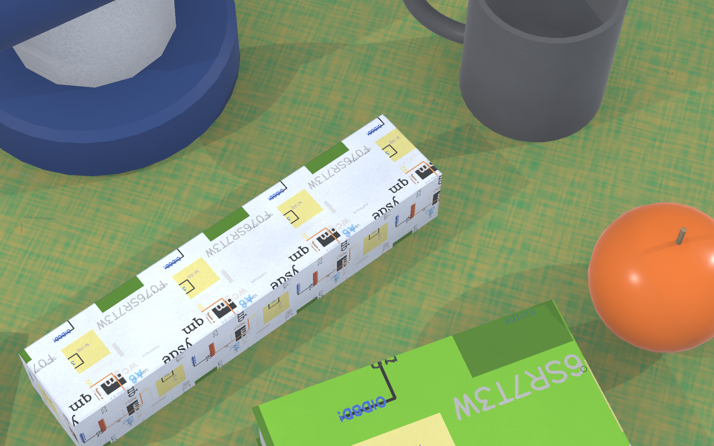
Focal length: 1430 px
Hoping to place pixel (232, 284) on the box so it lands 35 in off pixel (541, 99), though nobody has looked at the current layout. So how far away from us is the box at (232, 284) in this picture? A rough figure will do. 23 in.
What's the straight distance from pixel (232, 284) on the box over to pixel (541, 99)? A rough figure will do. 7 in.
